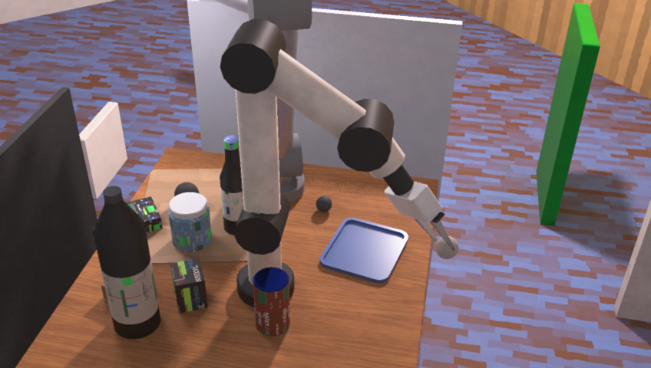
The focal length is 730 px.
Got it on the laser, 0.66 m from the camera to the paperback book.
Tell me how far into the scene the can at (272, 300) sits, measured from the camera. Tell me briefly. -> 1.31 m or so.
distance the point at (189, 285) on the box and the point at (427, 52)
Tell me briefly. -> About 0.91 m, straight-line.
